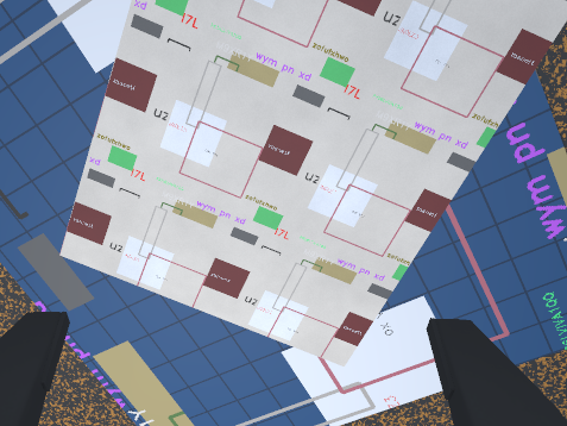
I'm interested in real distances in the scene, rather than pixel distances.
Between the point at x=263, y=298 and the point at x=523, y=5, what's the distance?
22.2 cm
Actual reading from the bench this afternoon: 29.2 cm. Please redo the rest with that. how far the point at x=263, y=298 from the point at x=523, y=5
29.2 cm
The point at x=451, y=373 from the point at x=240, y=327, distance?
37.1 cm
